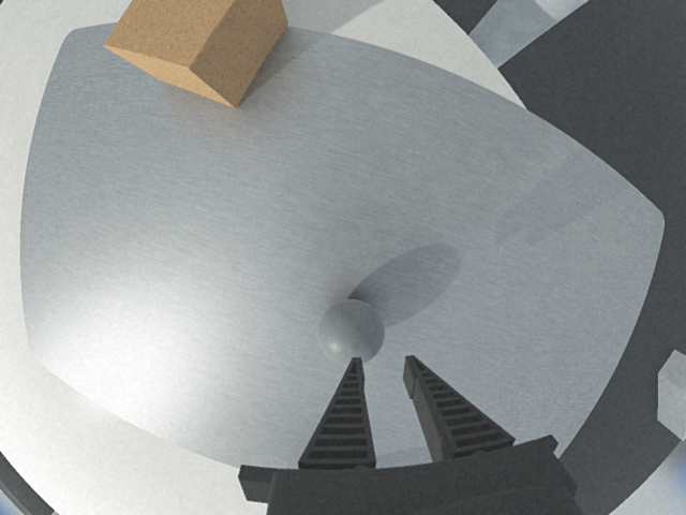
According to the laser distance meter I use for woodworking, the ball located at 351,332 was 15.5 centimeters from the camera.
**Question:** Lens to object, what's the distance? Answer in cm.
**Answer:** 15.5

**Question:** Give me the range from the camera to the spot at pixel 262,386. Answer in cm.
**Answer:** 20.4

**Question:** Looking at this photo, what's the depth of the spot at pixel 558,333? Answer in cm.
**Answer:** 20

